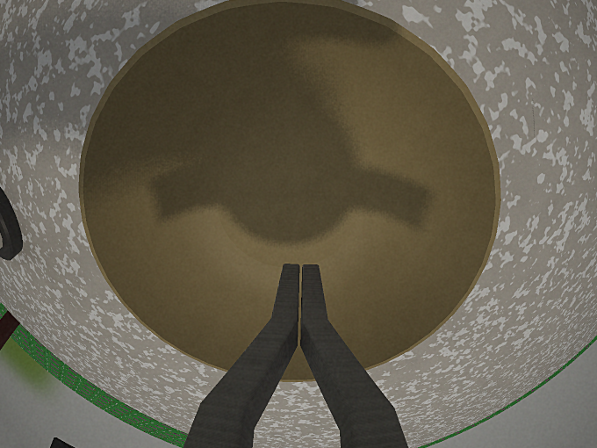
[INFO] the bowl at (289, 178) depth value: 5.3 inches
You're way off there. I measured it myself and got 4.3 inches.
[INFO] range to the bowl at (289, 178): 4.3 inches
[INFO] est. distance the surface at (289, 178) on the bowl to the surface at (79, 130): 4.6 inches
